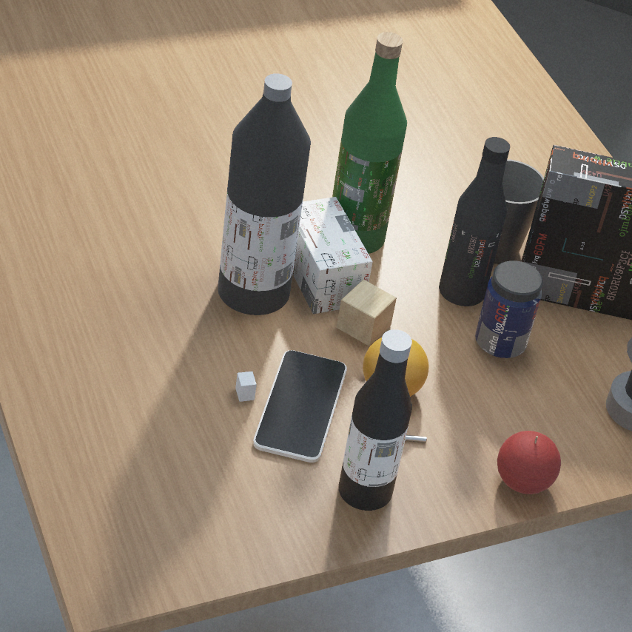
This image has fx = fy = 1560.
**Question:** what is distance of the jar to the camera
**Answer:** 182 centimeters

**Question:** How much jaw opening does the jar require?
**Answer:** 6 centimeters

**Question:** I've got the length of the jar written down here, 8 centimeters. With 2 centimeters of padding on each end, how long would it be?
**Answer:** 12 centimeters

